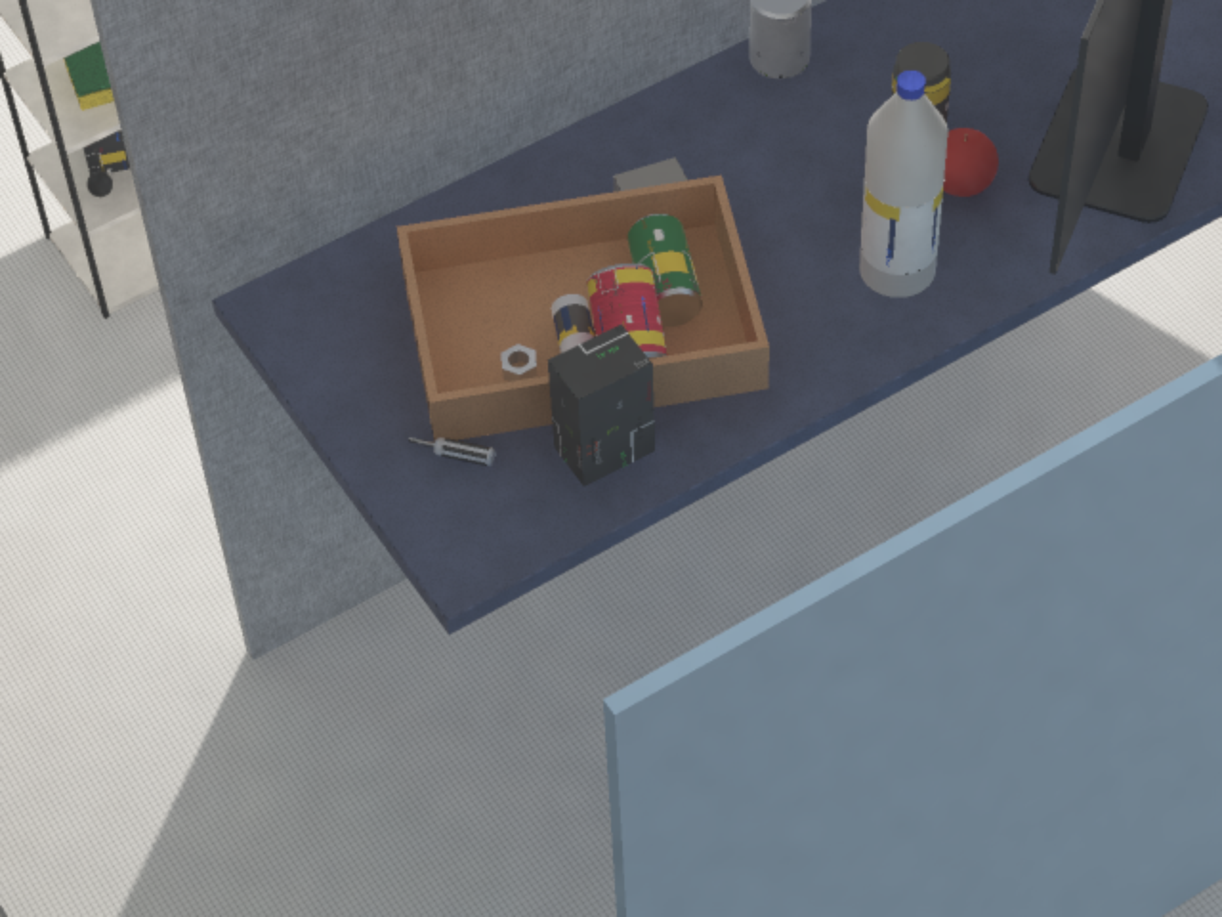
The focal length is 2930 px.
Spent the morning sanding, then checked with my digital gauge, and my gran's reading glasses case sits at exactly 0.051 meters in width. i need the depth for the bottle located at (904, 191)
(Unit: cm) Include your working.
Physical span ≈ 8.4 cm
Opposite edges: (866, 181), (942, 186)
Apparent span = sqrt((942 - 866)^2 + (186 - 181)^2) = 76 px
Distance = focal length * physical span / apparent span = 2930 * 8.4 / 76 = 323.8 cm
